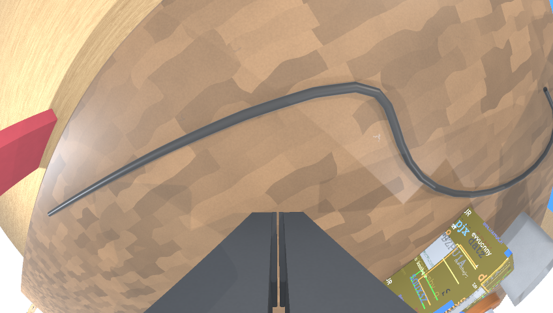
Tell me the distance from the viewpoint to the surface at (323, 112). approximately 0.08 m
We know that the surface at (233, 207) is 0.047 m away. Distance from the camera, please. 0.047 m
